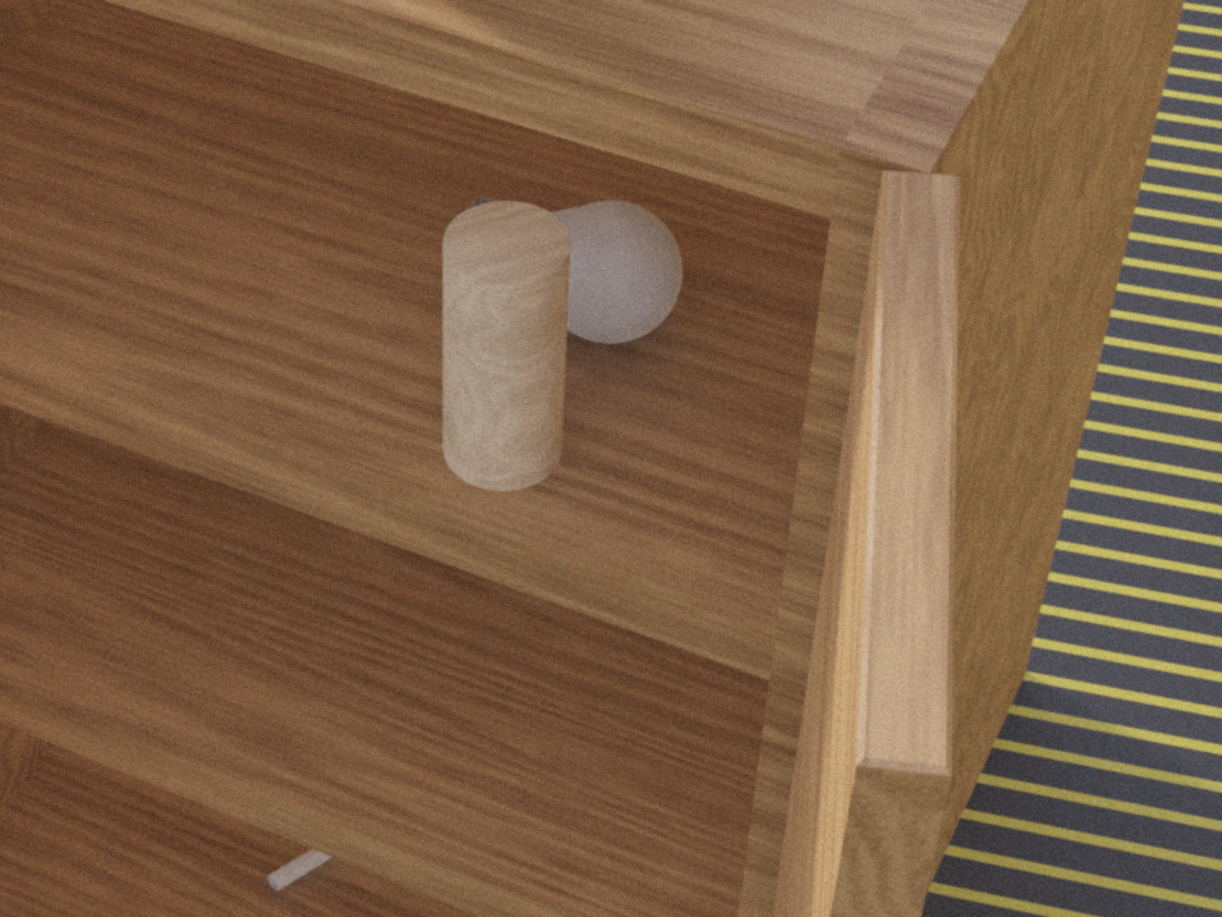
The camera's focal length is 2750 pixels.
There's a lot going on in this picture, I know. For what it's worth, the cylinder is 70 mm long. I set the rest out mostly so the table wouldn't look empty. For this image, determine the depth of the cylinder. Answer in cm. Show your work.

Physical size ~ 7.0 cm (given)
Edges: (507, 201), (507, 490)
Size in the image = 490 - 201 = 289 px
Distance from the camera = focal length * physical size / size in the image = 2750 * 7.0 / 289 = 66.6 cm
